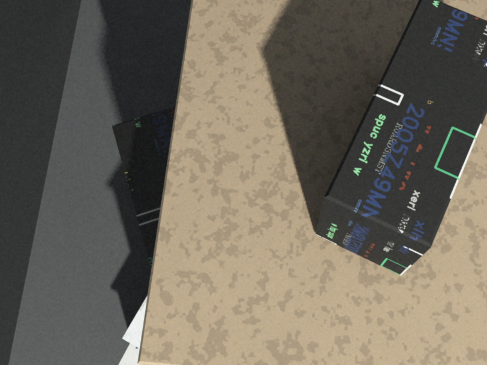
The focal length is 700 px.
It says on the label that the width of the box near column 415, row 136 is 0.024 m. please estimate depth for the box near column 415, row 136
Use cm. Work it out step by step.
Physical span = 2.4 cm (given)
Opposite edges: (364, 114), (467, 158)
Span in pixels = √((467 − 364)² + (158 − 114)²) = 112 px
Distance = focal length × physical span ÷ span in pixels = 700 × 2.4 ÷ 112 = 15.0 cm
